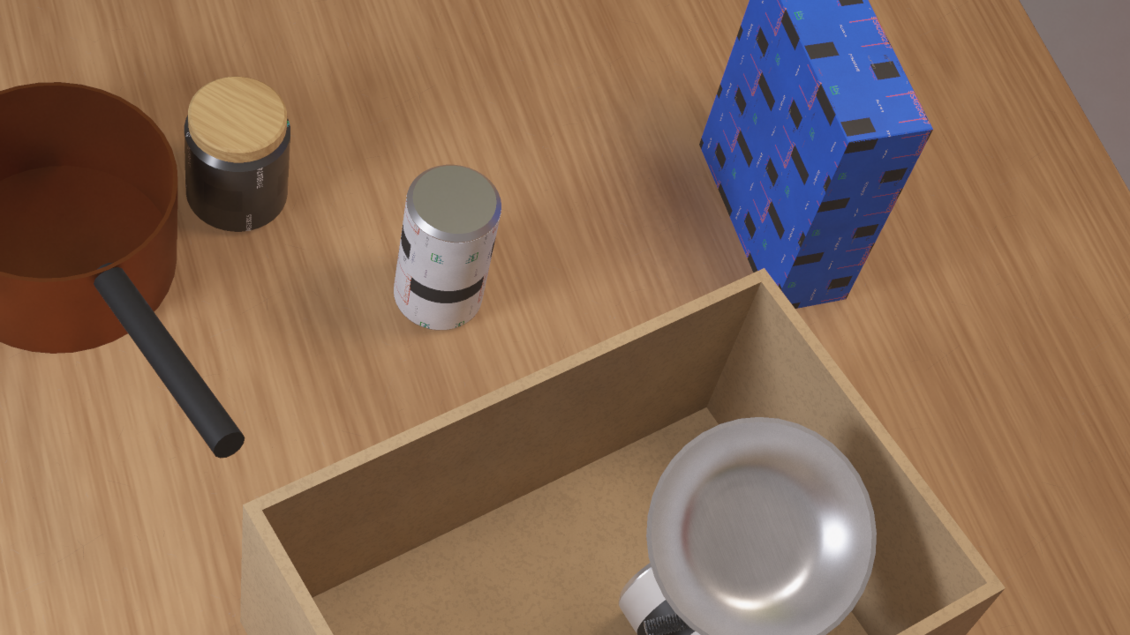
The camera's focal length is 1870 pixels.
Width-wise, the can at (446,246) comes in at 6.4 cm.
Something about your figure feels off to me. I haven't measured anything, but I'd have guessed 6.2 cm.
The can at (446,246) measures 6.4 cm across.
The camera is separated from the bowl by 117.8 cm.
